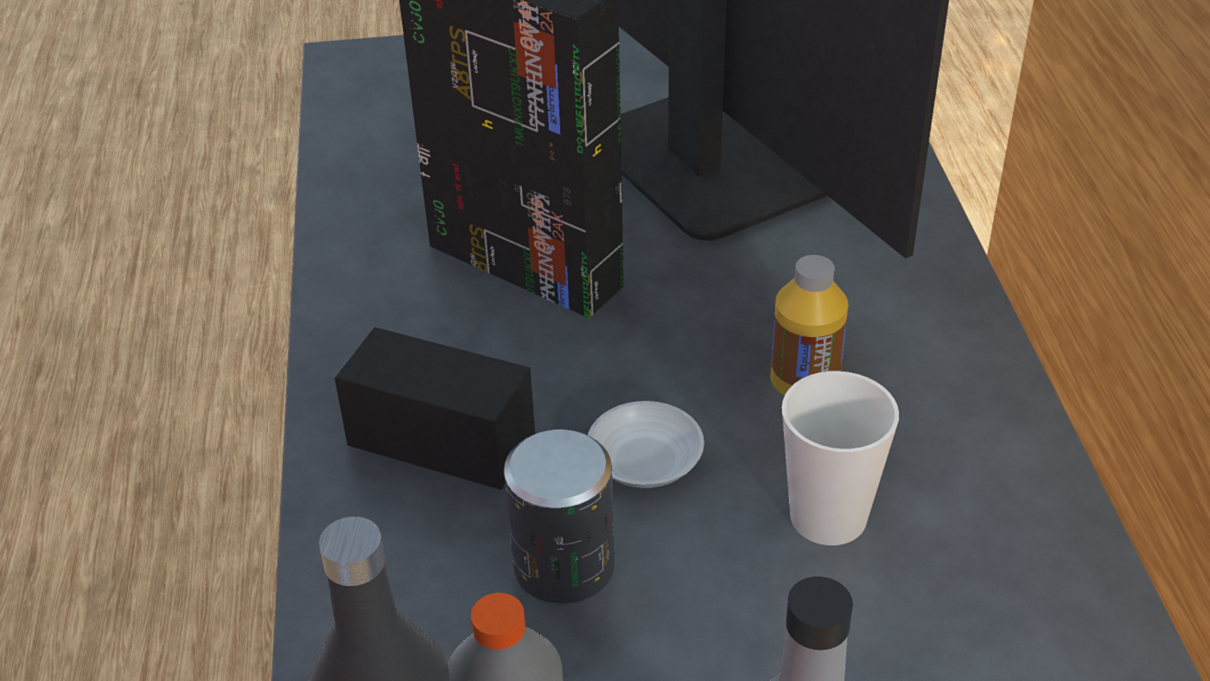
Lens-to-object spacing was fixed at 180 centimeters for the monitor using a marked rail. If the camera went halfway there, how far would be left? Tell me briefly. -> Going by the figure you gave, it's 90 centimeters.
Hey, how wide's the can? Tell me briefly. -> The can measures 9.9 centimeters across.
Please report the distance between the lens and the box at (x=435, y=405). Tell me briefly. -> Seen from the camera, the box at (x=435, y=405) lies at a depth of 156 centimeters.
